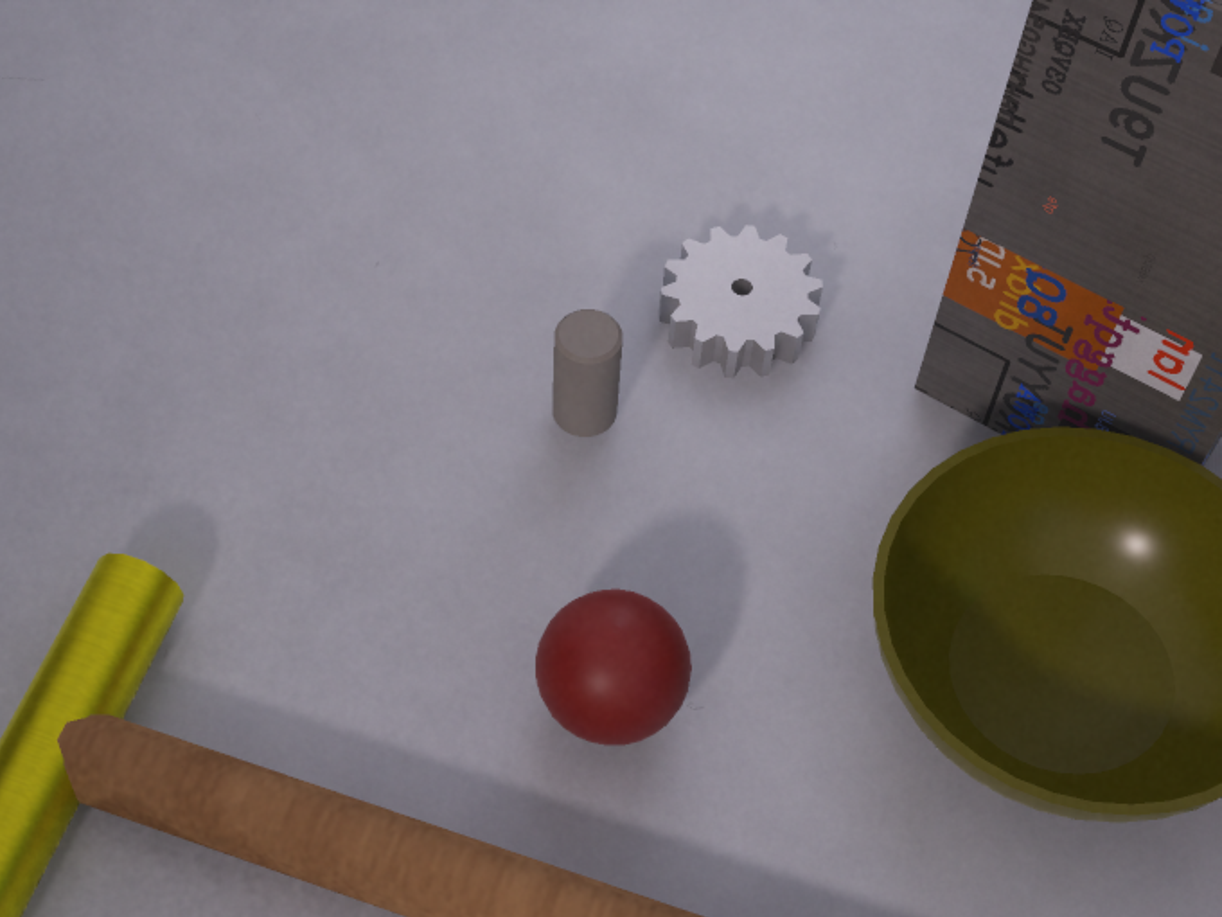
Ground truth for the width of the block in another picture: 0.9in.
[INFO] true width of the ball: 1.6in.
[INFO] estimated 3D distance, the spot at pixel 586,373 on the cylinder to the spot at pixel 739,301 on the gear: 2.7in.
